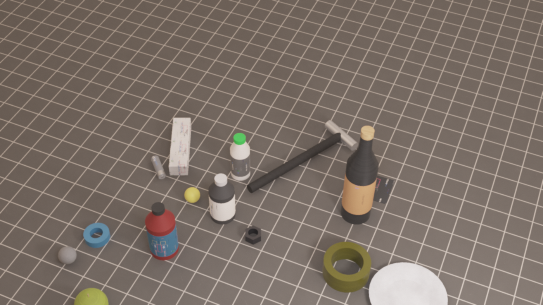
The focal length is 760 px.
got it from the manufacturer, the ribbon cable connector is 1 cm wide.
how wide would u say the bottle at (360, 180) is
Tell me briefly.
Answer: Around 7 cm across.
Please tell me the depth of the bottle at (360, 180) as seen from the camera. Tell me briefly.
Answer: Roughly 178 cm from the viewpoint.
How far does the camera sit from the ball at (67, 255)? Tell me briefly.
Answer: 179 cm.
